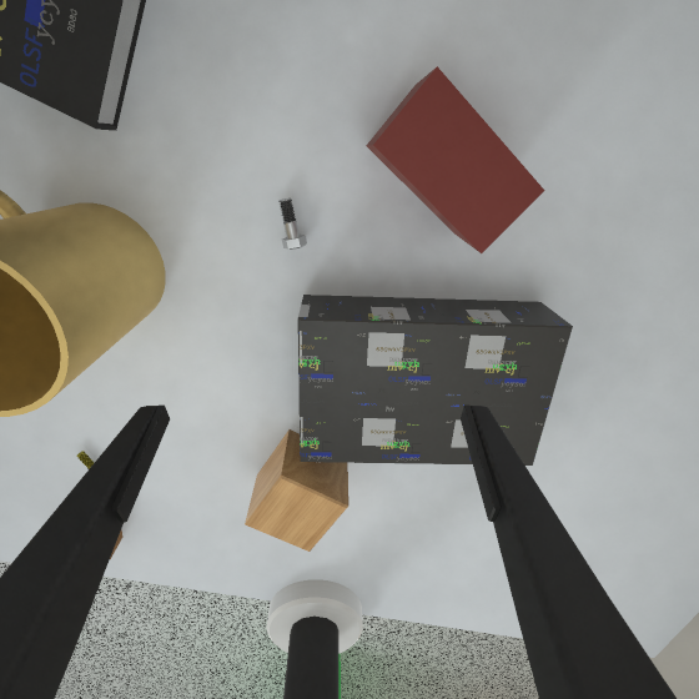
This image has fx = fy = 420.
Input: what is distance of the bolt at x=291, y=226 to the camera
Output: 24.3cm
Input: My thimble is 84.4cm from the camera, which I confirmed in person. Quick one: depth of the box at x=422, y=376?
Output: 24.9cm
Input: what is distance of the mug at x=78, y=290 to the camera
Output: 17.9cm
